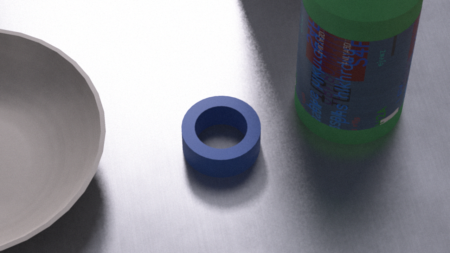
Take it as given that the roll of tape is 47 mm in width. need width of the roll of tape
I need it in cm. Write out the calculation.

True size ~ 4.7 cm, as given
Answer: 4.7 cm
